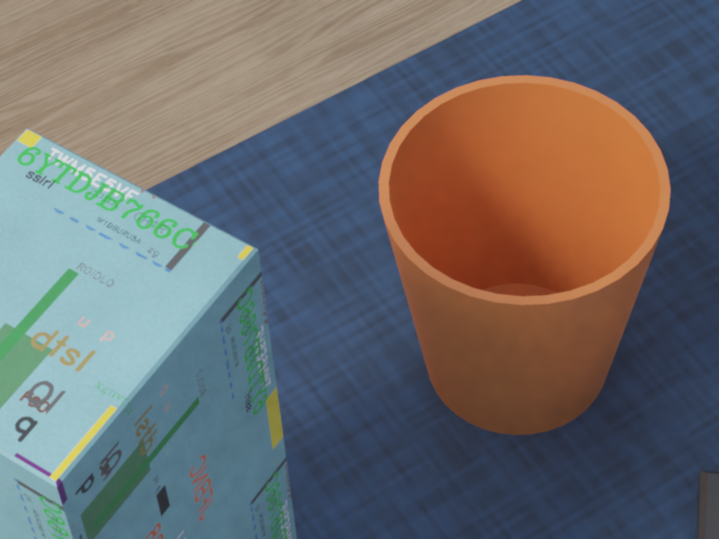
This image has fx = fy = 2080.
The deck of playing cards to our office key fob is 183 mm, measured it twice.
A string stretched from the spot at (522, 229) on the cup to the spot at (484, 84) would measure 65 mm.
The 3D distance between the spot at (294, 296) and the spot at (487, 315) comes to 124 mm.
